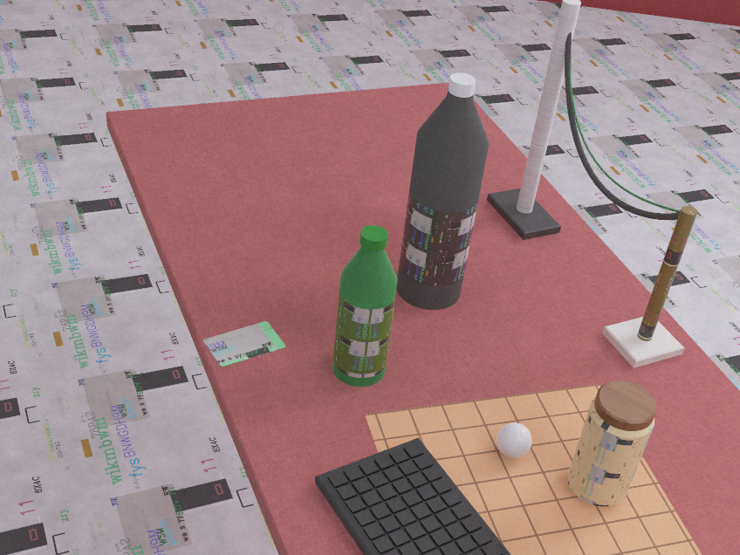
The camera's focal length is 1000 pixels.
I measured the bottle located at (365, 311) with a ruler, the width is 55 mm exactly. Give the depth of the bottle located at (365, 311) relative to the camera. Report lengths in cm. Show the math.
Physical size = 5.5 cm (given)
Opposite edges: (338, 302), (393, 309)
Apparent size = √((393 − 338)² + (309 − 302)²) = 55 px
Depth = focal length × physical size ÷ apparent size = 1000 × 5.5 ÷ 55 = 100.0 cm
